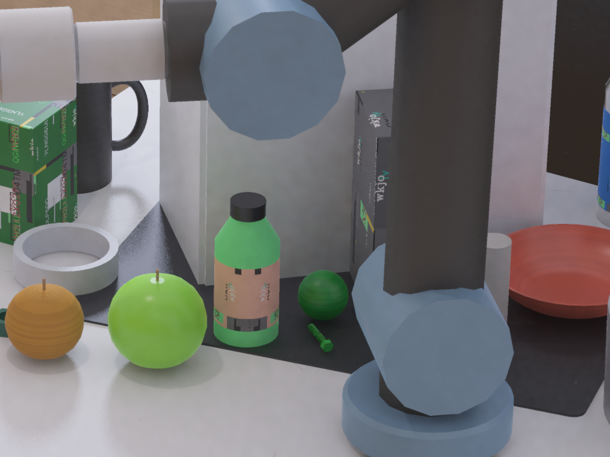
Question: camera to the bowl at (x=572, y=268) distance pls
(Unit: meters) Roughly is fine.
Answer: Looks like 2.9 m.

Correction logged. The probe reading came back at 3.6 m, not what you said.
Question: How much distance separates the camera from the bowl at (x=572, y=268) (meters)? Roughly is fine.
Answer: 3.6 m.

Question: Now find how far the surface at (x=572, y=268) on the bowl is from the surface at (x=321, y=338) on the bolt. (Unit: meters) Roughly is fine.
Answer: I get 0.3 m.

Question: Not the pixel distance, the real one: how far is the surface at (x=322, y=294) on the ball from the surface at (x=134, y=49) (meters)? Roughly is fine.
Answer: Straight line: 0.5 m.

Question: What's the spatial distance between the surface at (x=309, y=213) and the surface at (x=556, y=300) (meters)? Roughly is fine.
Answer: Straight line: 0.3 m.

